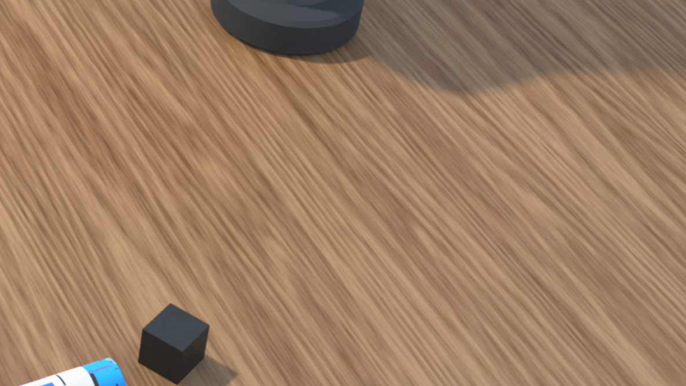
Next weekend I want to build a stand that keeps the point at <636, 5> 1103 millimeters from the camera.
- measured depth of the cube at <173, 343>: 976 millimeters
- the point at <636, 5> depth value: 1468 millimeters
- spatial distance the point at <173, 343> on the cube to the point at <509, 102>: 446 millimeters
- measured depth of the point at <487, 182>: 1215 millimeters
